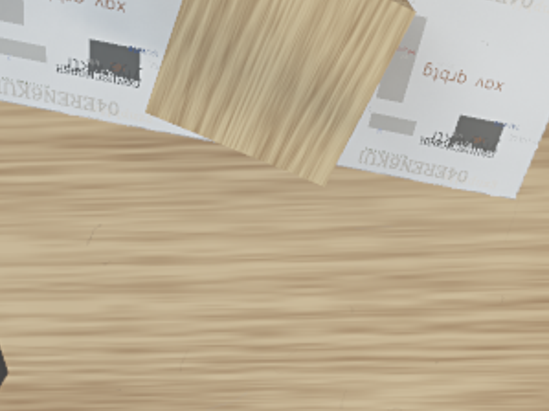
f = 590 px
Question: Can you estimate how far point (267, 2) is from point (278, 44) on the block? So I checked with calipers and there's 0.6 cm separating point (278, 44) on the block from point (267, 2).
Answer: 0.6 cm

